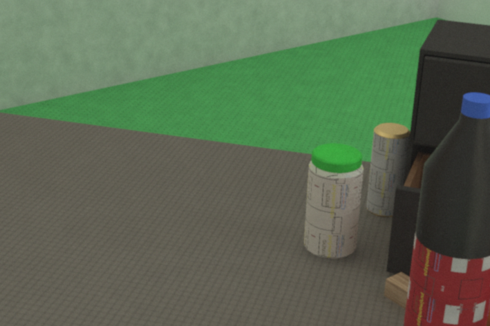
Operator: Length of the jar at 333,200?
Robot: 15.4 centimeters
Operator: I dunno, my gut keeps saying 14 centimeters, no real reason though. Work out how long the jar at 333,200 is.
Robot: 15.4 centimeters
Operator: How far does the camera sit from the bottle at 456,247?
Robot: 82.2 centimeters
